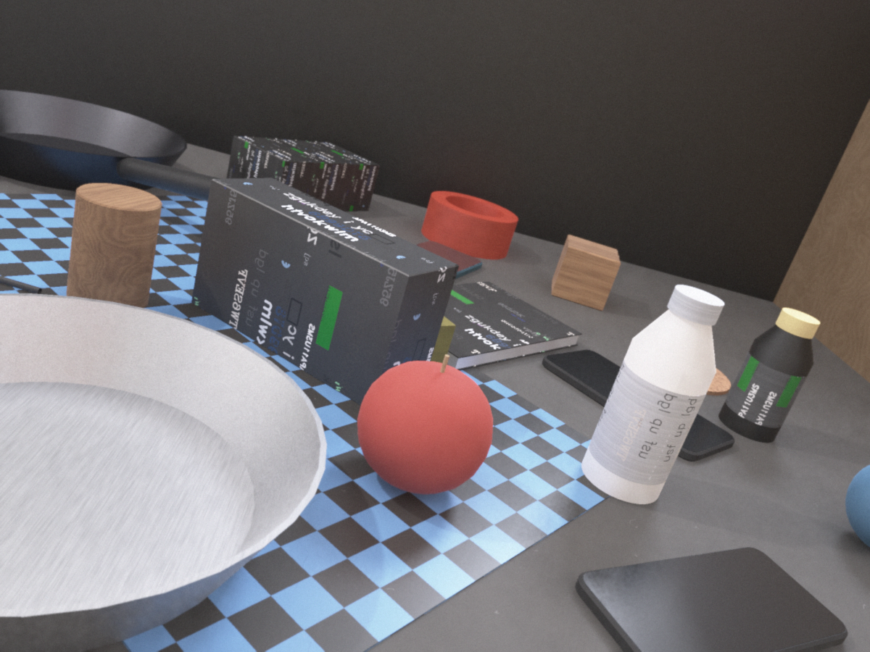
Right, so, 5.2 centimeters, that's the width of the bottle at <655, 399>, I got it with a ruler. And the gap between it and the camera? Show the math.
True span = 5.2 cm (from the question)
Edge pixels: (617, 375), (697, 411)
Span in the image = sqrt((697 - 617)**2 + (411 - 375)**2) = 88 px
Focal length ~ 750 px
Distance from the camera = focal length * true span / span in the image = 750 * 5.2 / 88 = 44.3 cm
